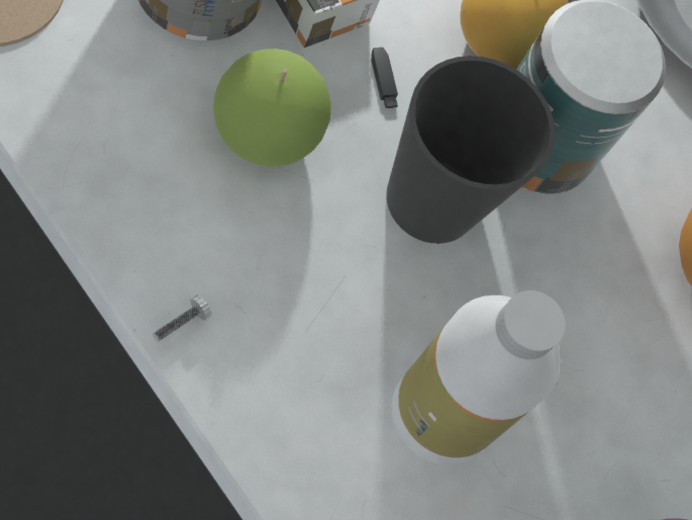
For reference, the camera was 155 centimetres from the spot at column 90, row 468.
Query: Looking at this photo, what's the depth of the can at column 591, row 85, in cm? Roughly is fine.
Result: 78 centimetres
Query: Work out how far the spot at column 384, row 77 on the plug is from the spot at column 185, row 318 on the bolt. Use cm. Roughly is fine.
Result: 22 centimetres
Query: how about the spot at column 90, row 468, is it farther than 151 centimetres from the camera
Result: yes
